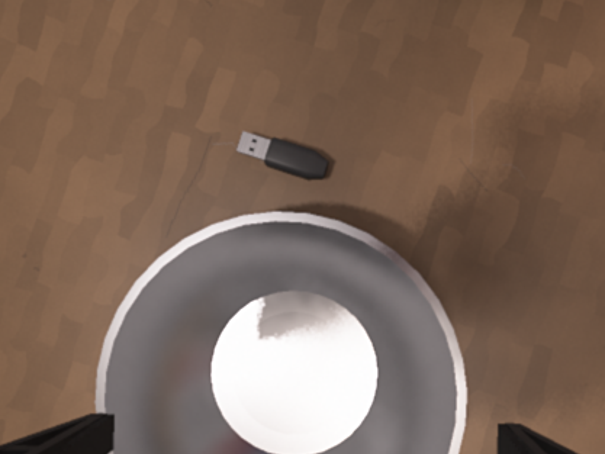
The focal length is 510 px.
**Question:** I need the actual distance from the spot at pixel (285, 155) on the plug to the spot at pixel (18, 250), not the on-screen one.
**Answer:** A straight line from the spot at pixel (285, 155) on the plug to the spot at pixel (18, 250) would be 117 mm long.

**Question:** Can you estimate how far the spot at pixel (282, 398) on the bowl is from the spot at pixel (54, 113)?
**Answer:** The vector from the spot at pixel (282, 398) on the bowl to the spot at pixel (54, 113) has a length of 149 mm.

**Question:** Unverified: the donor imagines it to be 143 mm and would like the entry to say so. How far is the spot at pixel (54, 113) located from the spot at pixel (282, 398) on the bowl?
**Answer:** Measured point to point, the spot at pixel (282, 398) on the bowl and the spot at pixel (54, 113) are 149 mm apart.

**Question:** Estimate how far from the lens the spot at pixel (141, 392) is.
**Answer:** The depth at the spot at pixel (141, 392) is 189 mm.

